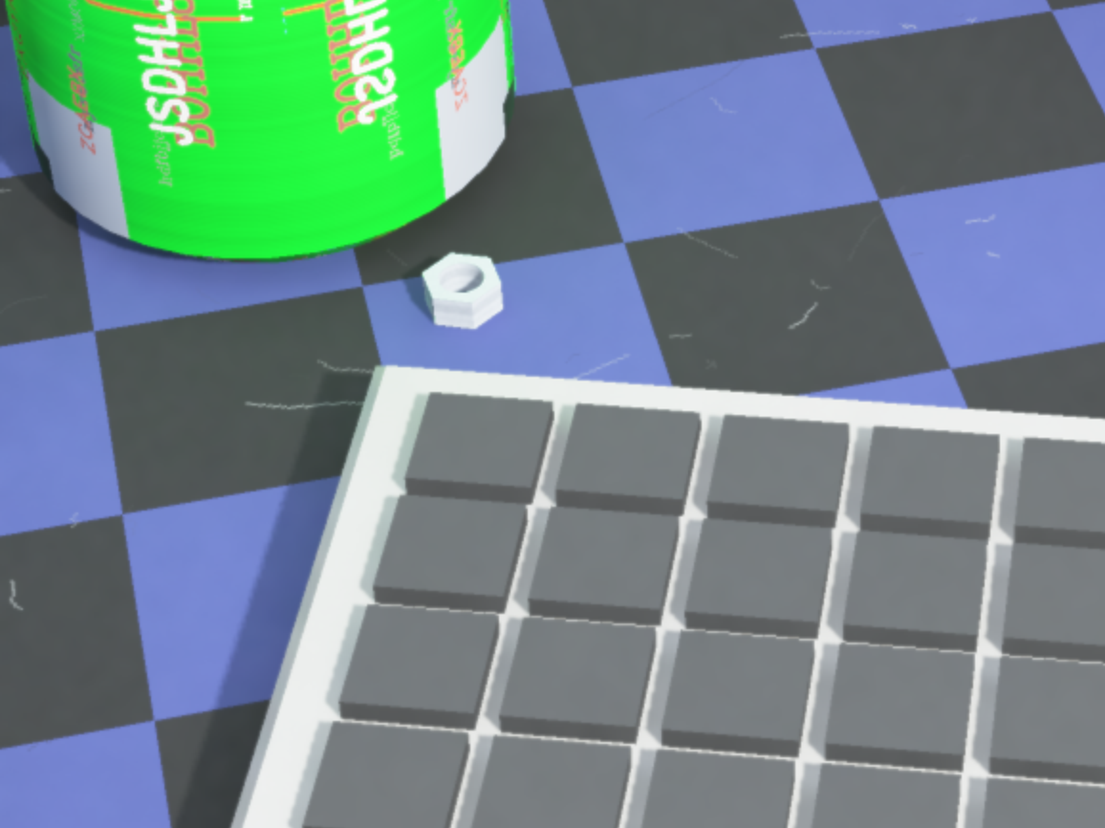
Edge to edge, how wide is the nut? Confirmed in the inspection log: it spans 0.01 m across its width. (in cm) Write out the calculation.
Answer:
Real span: about 1.0 cm (as stated)
So the width is 1.0 cm.
